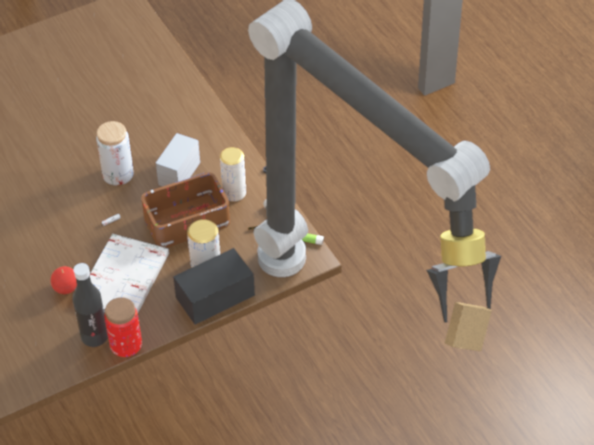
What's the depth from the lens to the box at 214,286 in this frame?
3.21 m.

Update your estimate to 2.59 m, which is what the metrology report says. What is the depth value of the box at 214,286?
2.59 m.

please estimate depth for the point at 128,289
2.65 m.

